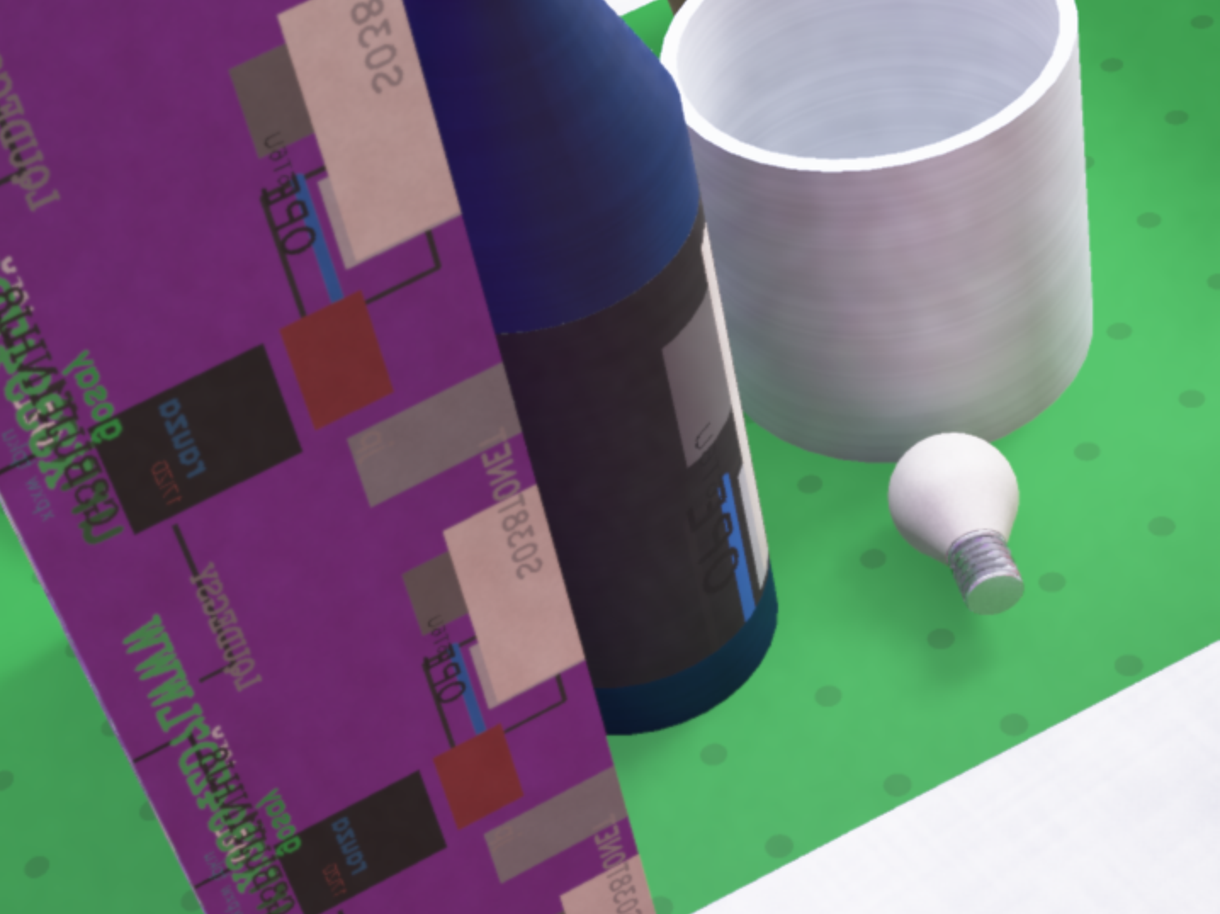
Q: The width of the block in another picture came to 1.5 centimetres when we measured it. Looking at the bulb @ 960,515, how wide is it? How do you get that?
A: Distance from the camera ≈ 49.5 cm
Edges: (895, 528), (1014, 521)
Span in pixels = √((1014 - 895)² + (528 - 521)²) = 119 px
Focal length ≈ 2550 px
True span = distance from the camera · span in pixels / focal length = 49.5 · 119 / 2550 = 2.3 cm
